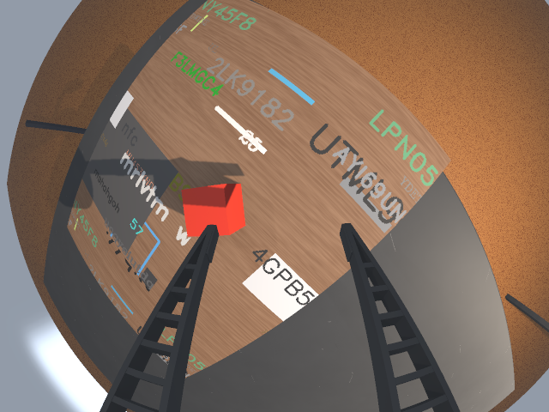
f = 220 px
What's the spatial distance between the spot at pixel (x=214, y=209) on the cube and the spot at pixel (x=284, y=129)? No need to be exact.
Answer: ~8 cm
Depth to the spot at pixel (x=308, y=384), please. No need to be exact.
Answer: ~18 cm
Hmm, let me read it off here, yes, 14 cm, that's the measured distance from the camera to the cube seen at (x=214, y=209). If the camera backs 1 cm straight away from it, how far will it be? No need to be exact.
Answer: 15 cm
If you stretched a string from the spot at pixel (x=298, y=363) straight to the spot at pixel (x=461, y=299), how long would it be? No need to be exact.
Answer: ~18 cm
